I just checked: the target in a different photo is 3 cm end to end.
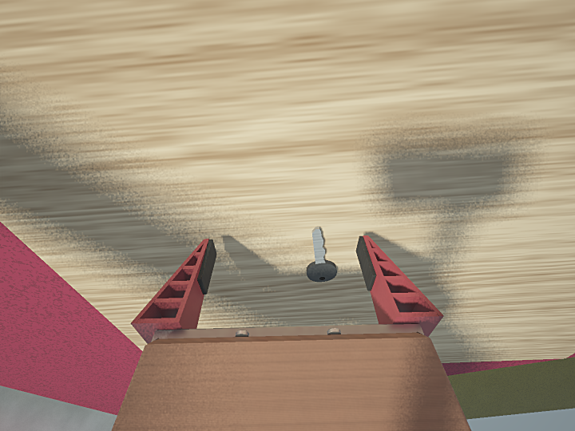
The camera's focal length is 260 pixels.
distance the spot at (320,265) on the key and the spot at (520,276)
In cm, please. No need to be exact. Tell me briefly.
Approximately 15 cm.

